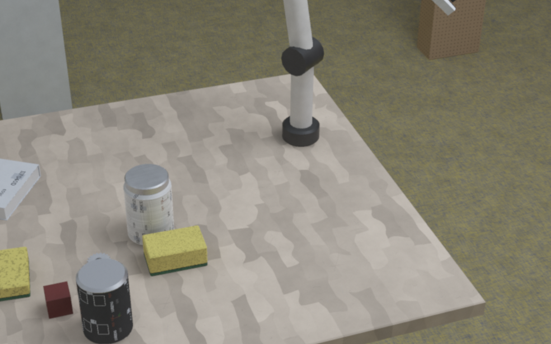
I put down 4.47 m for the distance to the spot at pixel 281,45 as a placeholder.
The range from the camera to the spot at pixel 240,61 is 3.67 m.
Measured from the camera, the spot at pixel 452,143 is 3.22 m away.
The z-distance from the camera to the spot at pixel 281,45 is 3.78 m.
